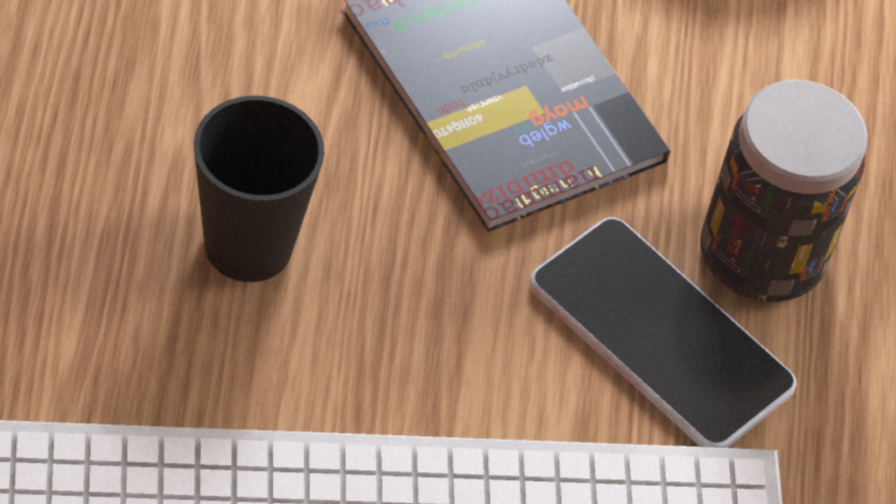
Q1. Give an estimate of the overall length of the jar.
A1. 0.13 m

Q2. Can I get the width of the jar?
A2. 0.07 m

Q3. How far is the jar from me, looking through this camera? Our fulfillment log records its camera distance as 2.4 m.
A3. 2.4 m

